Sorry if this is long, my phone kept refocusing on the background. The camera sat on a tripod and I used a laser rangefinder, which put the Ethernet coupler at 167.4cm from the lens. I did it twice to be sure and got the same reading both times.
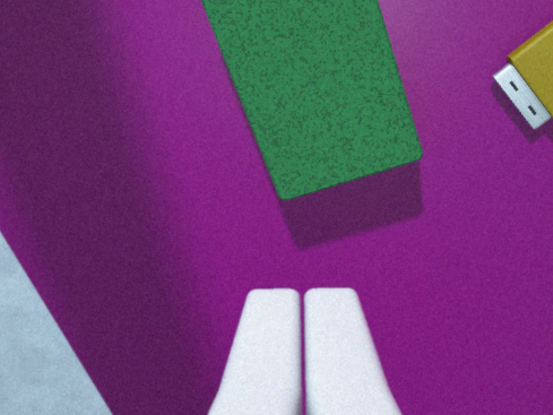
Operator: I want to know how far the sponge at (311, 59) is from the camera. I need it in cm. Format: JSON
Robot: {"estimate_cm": 23.5}
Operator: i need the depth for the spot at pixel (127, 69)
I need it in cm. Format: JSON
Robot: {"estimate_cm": 27.2}
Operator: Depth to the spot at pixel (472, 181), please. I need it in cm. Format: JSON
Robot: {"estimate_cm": 27.4}
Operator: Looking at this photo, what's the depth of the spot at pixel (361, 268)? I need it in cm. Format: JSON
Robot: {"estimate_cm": 29.8}
